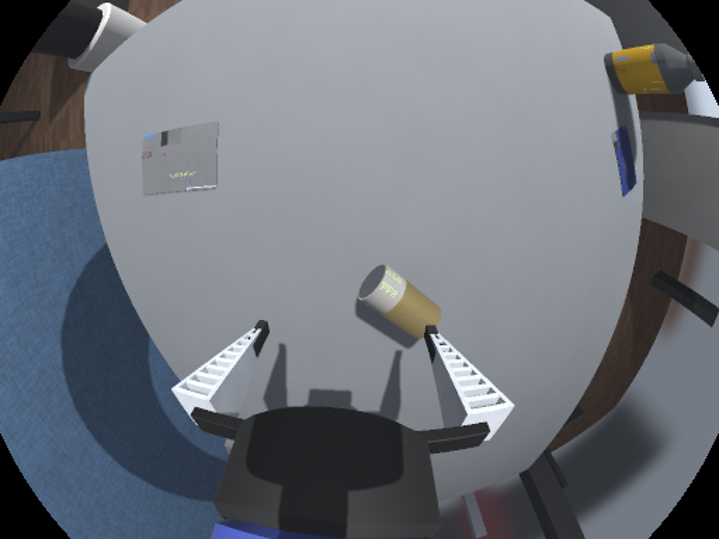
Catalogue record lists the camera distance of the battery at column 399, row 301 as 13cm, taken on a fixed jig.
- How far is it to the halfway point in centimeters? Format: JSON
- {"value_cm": 6.5}
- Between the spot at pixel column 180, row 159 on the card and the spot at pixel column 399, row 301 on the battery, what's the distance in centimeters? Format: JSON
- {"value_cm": 15.8}
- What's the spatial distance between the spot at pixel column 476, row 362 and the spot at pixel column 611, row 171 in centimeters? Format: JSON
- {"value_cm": 22.1}
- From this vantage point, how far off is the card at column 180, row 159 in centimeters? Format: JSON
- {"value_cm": 11.3}
